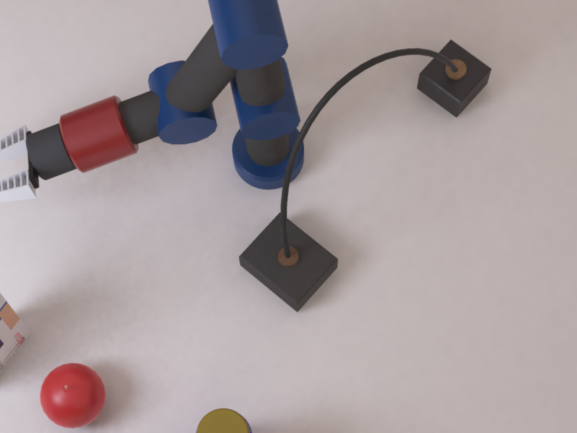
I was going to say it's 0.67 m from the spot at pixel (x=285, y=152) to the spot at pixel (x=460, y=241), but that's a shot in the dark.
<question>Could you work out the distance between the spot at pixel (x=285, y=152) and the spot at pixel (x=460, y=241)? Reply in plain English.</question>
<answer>Straight-line distance, the spot at pixel (x=285, y=152) to the spot at pixel (x=460, y=241): 0.25 m.</answer>
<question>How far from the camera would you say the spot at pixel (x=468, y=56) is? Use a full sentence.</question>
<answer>Measured from the camera, the spot at pixel (x=468, y=56) is 1.62 m away.</answer>
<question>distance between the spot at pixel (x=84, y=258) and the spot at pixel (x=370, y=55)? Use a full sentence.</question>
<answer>The segment joining the spot at pixel (x=84, y=258) and the spot at pixel (x=370, y=55) has a length of 0.46 m.</answer>
